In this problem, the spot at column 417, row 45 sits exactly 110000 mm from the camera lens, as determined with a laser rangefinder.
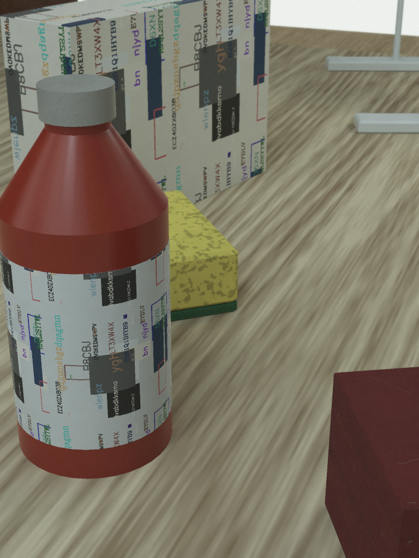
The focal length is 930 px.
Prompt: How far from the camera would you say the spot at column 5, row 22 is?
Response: About 576 mm

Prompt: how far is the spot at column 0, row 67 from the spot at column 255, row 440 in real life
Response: About 798 mm

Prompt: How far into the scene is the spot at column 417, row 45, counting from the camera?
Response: About 4520 mm, going by the photo. Is 110000 mm a typo?

